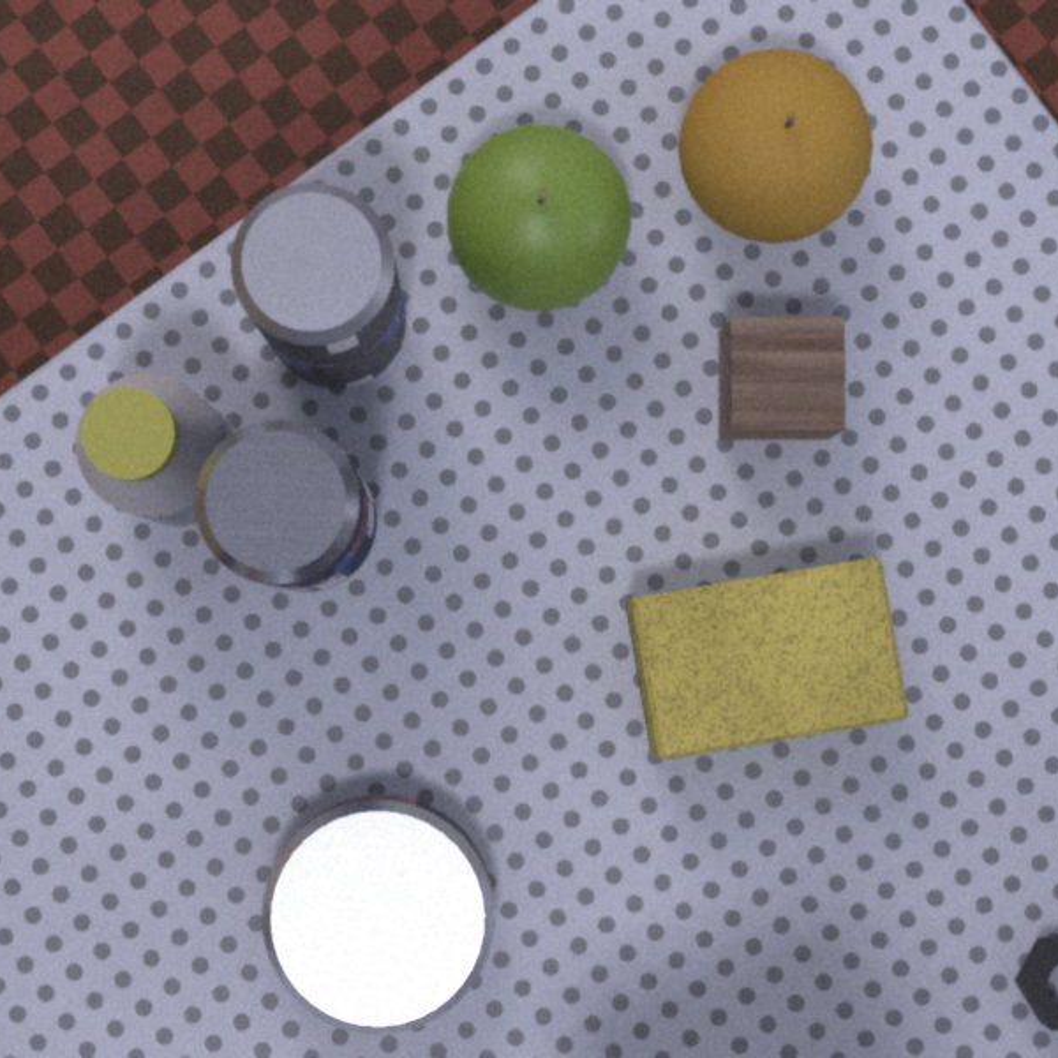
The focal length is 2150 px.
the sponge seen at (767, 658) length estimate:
9.4 cm
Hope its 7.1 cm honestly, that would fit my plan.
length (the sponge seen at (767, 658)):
9.4 cm
